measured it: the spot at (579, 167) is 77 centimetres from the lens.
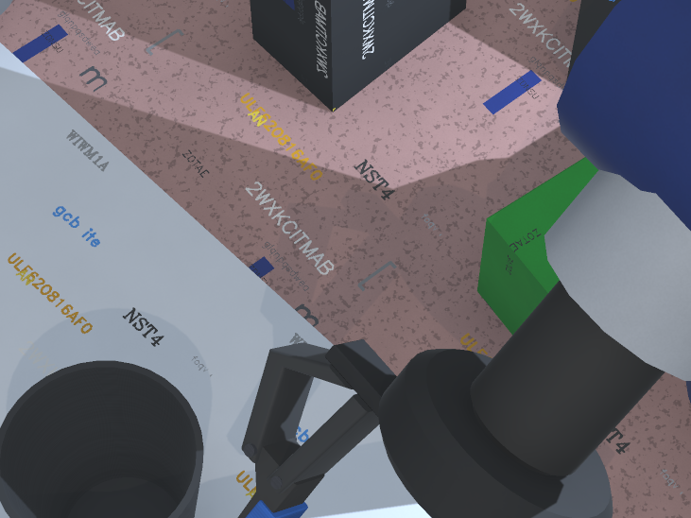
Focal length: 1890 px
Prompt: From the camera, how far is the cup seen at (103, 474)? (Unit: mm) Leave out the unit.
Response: 772

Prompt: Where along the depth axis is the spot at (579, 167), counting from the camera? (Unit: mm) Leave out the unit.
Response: 770

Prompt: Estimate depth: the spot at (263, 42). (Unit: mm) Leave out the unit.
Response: 872

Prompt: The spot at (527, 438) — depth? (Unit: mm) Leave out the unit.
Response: 519

